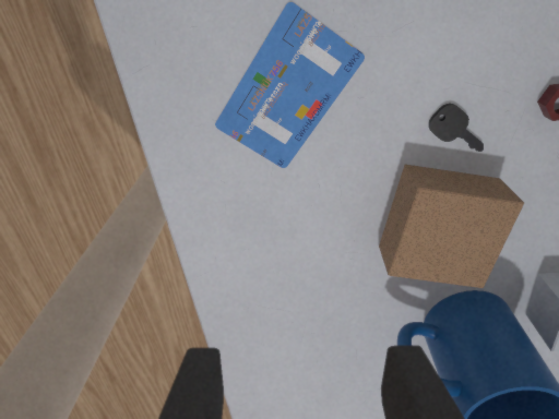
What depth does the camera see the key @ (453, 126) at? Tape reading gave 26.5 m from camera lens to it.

26.5 m can't be right. It looks like about 26.5 cm.

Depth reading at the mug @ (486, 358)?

27.8 cm

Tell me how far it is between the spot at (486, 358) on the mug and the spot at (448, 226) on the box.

9.3 cm

